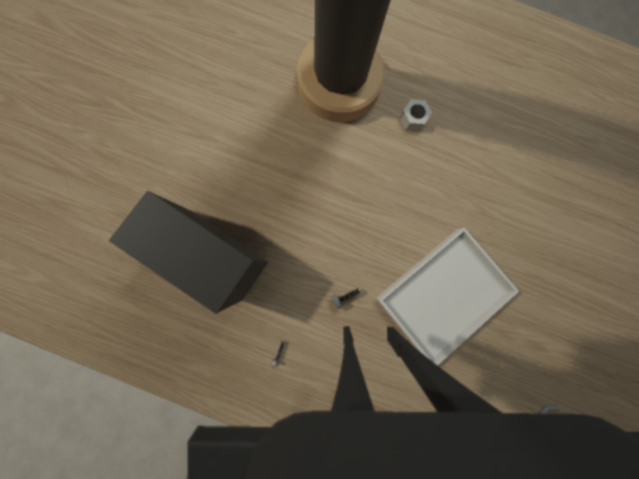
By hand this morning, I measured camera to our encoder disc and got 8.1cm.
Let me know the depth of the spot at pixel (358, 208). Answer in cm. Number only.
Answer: 25.3
